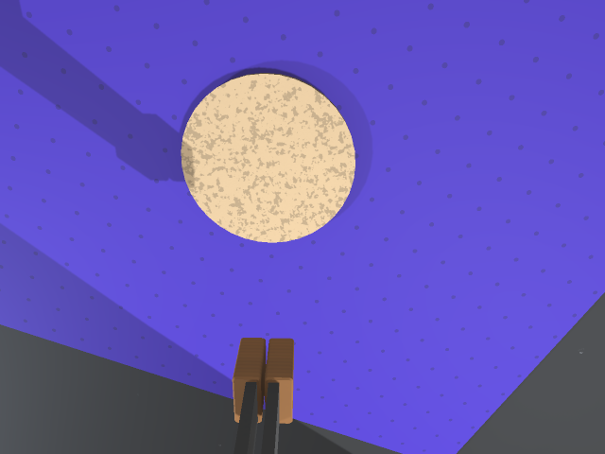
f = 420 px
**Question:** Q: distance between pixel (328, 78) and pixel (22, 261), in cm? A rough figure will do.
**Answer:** ~20 cm

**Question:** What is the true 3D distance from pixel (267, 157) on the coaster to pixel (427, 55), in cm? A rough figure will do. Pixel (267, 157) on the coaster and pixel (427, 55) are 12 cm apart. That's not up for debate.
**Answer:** 12 cm

